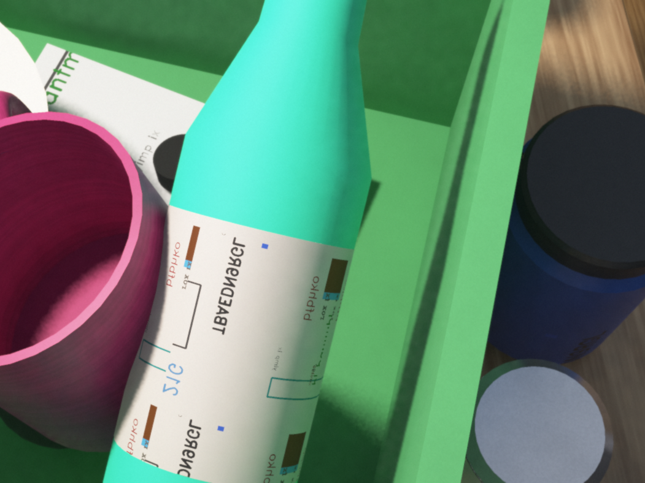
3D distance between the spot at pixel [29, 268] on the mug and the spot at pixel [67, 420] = 7.9 centimetres
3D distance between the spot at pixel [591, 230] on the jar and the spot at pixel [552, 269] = 2.3 centimetres
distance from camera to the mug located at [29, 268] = 39.8 centimetres
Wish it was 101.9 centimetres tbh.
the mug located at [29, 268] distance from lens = 39.8 centimetres
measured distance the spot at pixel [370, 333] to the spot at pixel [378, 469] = 7.3 centimetres
